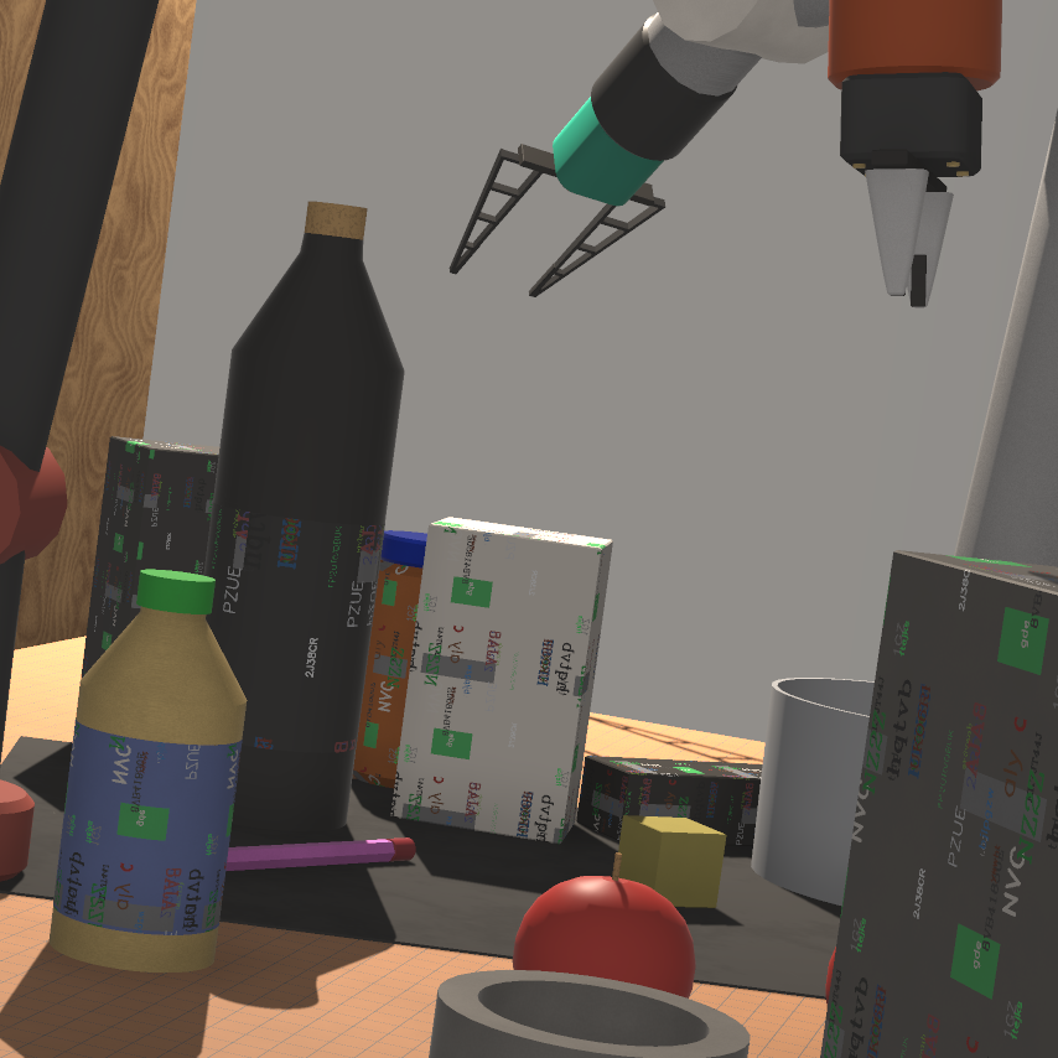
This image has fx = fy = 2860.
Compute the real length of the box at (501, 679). approx. 0.16 m
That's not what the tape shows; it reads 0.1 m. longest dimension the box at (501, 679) 0.1 m
